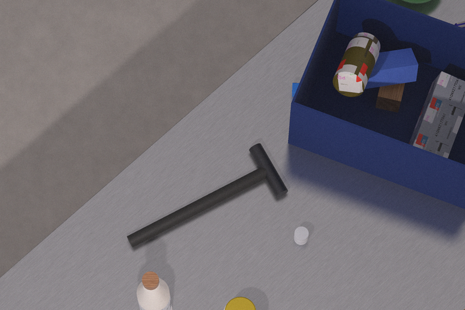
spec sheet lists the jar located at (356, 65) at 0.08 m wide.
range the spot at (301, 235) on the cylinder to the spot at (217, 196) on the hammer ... 0.24 m.
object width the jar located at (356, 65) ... 0.08 m.
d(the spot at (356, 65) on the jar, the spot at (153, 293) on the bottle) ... 0.76 m.
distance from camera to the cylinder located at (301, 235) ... 4.23 m.
